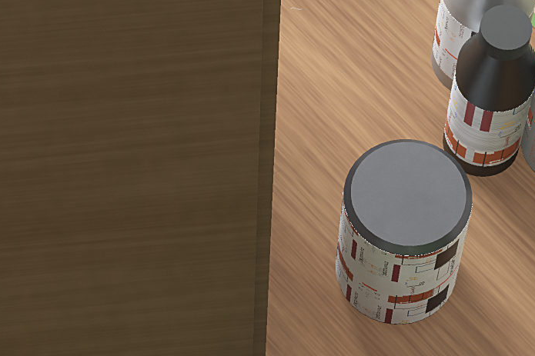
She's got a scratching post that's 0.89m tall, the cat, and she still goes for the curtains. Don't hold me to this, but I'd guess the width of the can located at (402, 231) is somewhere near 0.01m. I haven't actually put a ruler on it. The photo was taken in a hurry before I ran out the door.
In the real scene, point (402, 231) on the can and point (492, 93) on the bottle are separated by 0.11m, point to point.
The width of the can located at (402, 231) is 0.07m.
